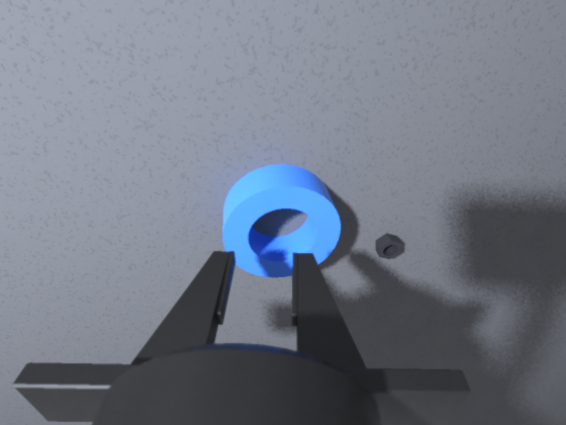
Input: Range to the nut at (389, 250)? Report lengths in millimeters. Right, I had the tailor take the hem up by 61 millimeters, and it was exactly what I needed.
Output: Approximately 188 millimeters.
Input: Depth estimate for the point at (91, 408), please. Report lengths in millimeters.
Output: Approximately 85 millimeters.
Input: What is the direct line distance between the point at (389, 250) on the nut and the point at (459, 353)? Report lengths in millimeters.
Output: Approximately 167 millimeters.
